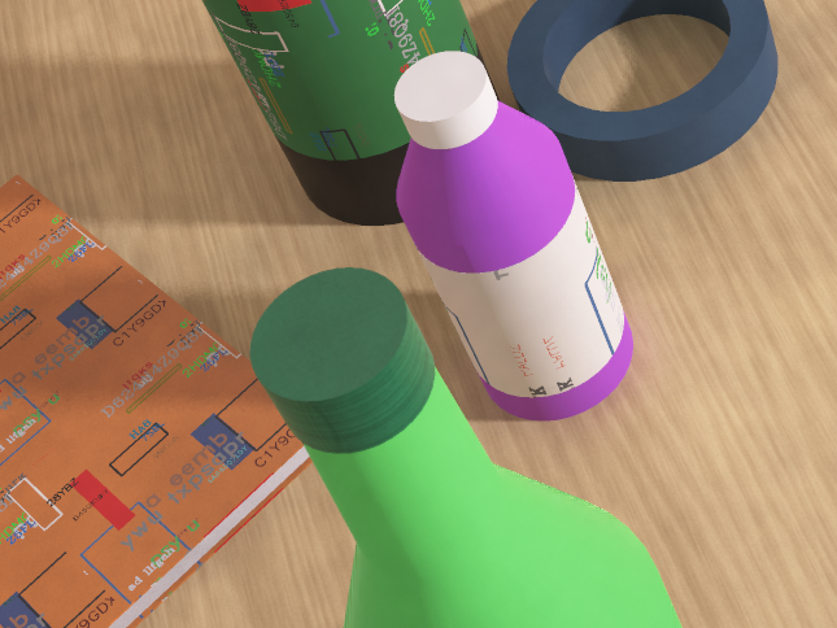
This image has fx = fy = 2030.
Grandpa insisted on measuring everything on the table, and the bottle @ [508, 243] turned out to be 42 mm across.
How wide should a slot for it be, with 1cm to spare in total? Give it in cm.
5.2cm.
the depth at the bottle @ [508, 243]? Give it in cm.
49.7cm.
